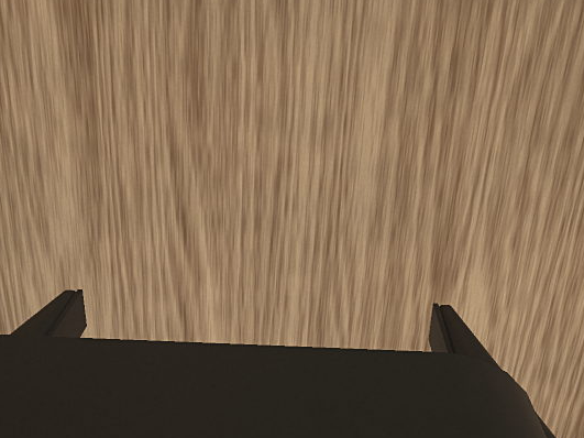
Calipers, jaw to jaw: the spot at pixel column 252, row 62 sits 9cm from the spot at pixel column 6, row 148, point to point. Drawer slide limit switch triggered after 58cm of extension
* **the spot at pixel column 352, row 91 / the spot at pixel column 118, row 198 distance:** 9cm
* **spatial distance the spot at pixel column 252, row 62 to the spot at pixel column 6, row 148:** 9cm
